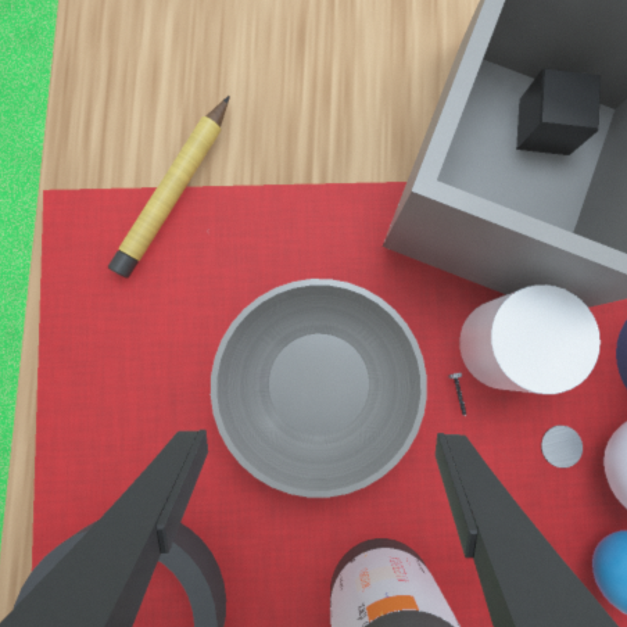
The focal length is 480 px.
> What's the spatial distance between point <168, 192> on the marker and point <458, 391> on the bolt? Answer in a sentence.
From point <168, 192> on the marker to point <458, 391> on the bolt it is 19.3cm.
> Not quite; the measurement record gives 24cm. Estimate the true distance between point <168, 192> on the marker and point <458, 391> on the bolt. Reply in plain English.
Straight-line distance, point <168, 192> on the marker to point <458, 391> on the bolt: 24cm.
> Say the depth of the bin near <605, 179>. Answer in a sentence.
The depth at the bin near <605, 179> is 32cm.
